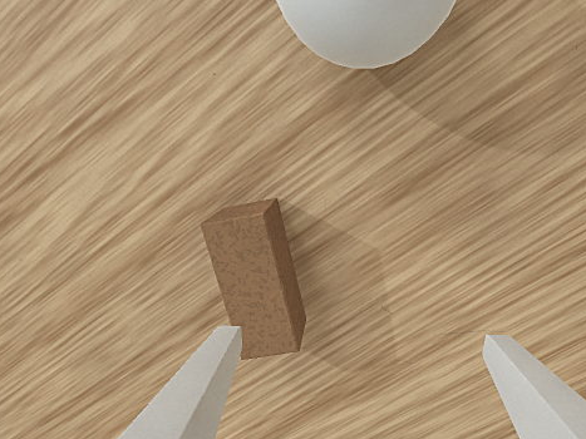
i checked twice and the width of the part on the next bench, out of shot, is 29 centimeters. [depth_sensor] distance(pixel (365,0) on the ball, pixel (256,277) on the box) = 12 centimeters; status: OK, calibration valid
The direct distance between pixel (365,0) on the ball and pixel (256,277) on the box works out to 12 centimeters.
